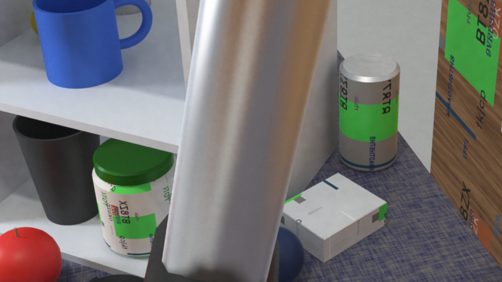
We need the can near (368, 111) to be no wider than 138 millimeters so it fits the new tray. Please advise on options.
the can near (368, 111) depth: 924 millimeters
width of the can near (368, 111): 64 millimeters
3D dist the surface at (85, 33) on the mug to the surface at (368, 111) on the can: 316 millimeters
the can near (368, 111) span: 133 millimeters
